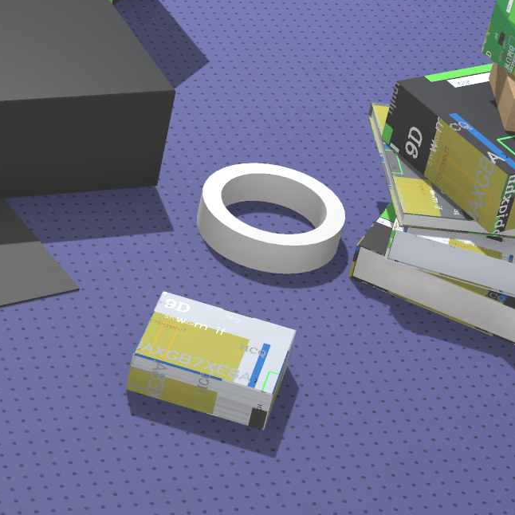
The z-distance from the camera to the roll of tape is 4.5 ft.
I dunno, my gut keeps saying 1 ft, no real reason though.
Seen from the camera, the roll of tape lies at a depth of 4.5 ft.
